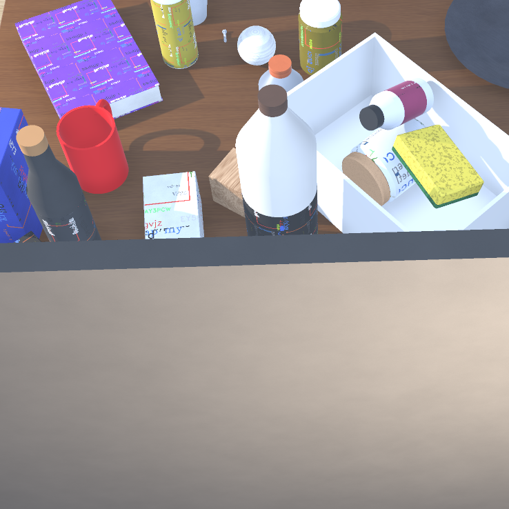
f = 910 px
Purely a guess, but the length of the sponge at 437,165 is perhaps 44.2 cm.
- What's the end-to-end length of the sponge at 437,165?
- 11 cm.
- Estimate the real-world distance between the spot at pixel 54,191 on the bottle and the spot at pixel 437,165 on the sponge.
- 45.6 cm.
